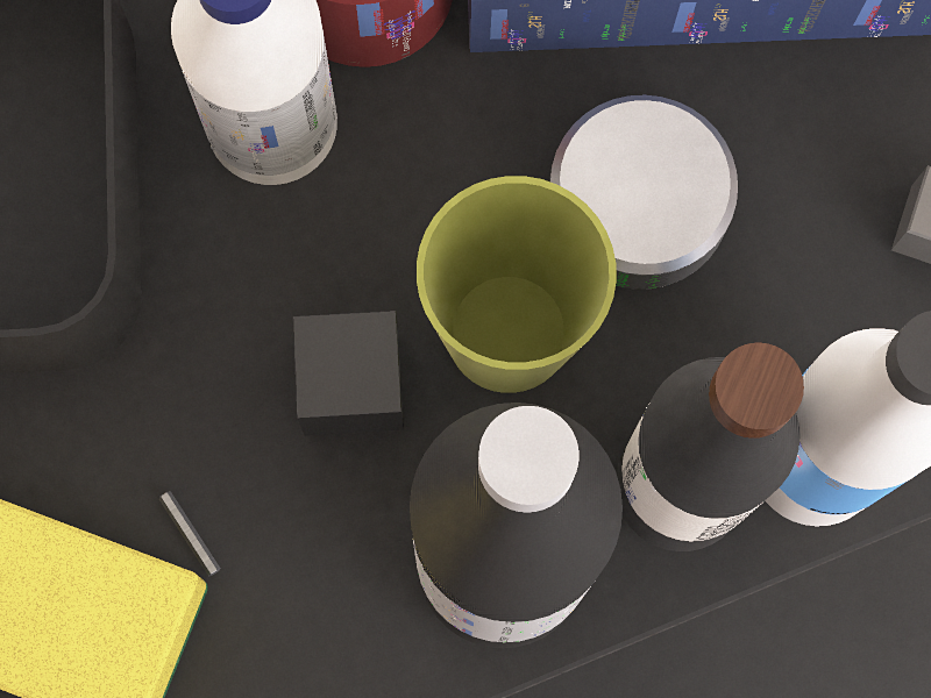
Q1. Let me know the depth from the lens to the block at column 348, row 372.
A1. Around 85 centimeters.

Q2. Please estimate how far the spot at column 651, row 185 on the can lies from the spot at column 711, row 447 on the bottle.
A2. Around 20.4 centimeters.

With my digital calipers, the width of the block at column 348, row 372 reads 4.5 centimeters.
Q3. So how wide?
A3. 4.5 centimeters.

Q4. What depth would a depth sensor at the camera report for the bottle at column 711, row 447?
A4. Around 70.8 centimeters.

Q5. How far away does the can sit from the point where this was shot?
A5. Around 88 centimeters.

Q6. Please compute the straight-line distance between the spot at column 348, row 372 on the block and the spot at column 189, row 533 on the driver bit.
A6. Around 10.5 centimeters.

